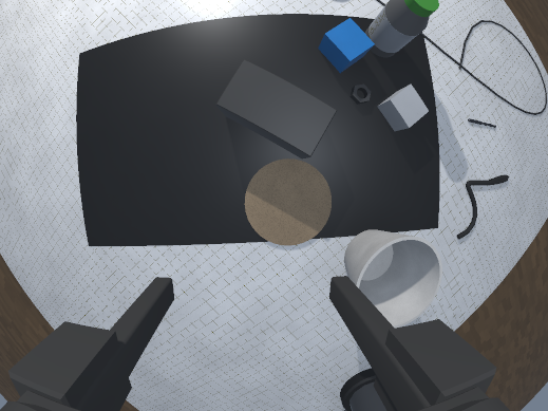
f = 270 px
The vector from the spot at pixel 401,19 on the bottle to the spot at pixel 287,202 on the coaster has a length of 21.7 cm.
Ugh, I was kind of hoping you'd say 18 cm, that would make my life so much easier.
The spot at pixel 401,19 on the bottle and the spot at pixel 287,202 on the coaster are 21.7 cm apart.
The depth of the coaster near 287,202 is 28 cm.
